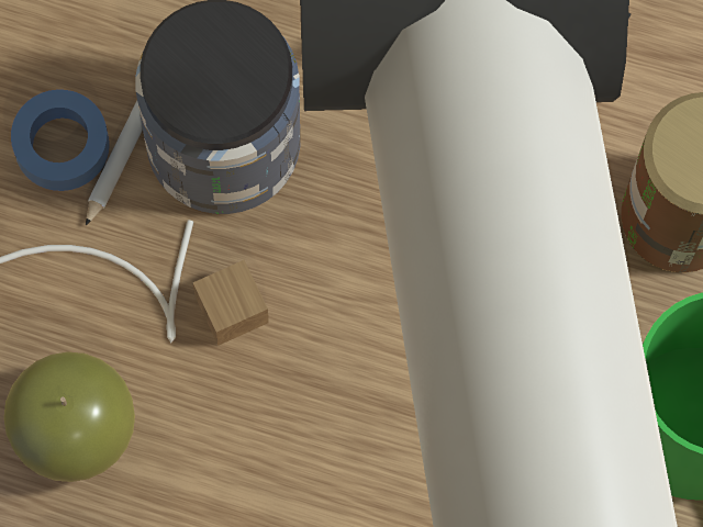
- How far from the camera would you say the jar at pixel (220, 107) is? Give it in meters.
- 1.476 metres.
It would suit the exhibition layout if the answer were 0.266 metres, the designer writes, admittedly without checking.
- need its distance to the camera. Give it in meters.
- Roughly 1.476 metres.
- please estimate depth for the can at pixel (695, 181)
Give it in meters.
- Maybe 1.471 metres.
